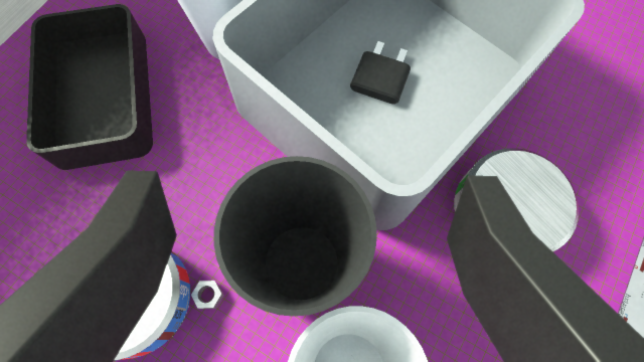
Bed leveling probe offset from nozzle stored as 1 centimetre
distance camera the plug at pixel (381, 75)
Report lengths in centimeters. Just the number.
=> 37
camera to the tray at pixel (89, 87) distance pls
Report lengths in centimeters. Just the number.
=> 38
